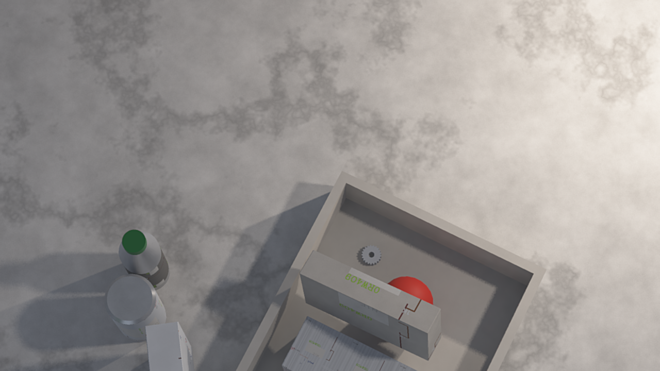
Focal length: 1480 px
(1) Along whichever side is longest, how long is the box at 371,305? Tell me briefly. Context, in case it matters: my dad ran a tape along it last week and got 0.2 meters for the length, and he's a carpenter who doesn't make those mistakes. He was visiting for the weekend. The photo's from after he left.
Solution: Along its longest axis, the box at 371,305 measures 0.2 meters.
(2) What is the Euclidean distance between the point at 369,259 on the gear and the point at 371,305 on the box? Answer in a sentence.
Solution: From the point at 369,259 on the gear to the point at 371,305 on the box it is 0.18 meters.
